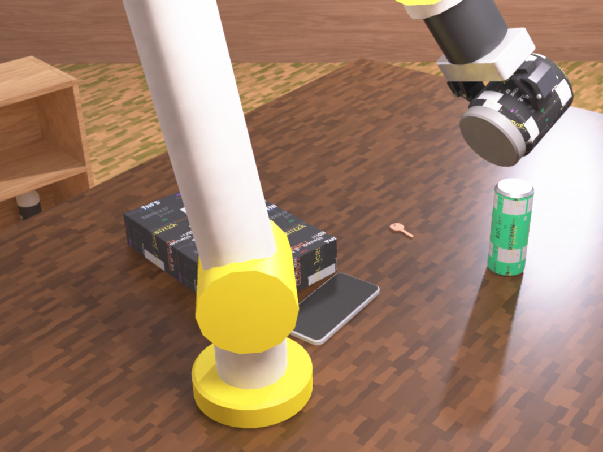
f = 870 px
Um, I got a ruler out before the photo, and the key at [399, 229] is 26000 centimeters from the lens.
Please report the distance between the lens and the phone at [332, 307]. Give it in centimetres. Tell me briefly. I'd estimate 117.2 centimeters.
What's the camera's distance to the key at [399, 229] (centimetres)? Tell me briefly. Roughly 135.7 centimeters. The 26000 centimeters figure must have the wrong number or unit.
